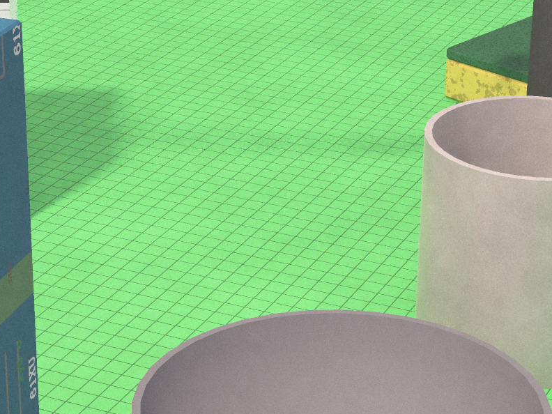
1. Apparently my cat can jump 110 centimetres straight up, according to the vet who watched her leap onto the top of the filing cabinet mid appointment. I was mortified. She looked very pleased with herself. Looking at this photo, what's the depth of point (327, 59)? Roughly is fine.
roughly 111 centimetres
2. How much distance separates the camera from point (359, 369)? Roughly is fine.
roughly 73 centimetres
